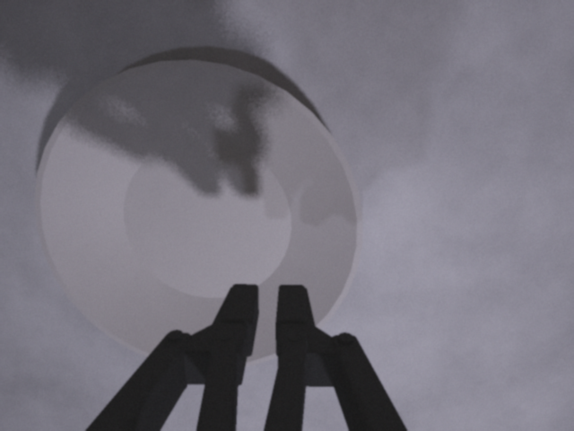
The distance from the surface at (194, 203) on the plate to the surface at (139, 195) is 3 cm.
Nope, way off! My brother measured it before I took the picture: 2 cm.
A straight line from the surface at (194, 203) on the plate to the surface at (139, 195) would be 2 cm long.
